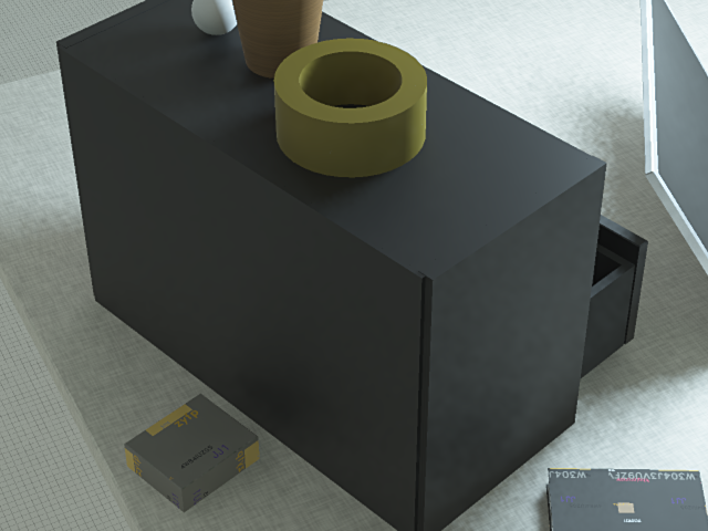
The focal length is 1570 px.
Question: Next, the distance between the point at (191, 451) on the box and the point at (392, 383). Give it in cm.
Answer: 21.3 cm

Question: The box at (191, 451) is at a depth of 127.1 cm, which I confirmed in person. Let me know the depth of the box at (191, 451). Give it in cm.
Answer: 127.1 cm

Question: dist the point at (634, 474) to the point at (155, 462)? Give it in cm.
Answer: 38.6 cm

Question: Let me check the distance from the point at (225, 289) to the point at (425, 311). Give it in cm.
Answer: 24.1 cm

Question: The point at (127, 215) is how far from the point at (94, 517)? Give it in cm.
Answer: 83.2 cm

